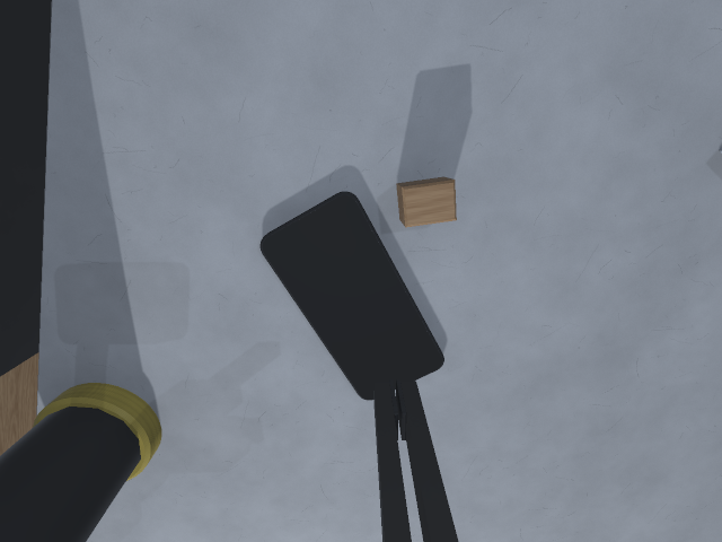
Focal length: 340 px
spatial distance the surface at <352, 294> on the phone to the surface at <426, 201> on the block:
8.5 centimetres
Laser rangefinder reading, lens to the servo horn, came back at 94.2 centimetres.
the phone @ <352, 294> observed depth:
24.3 centimetres
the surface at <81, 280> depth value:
24.3 centimetres
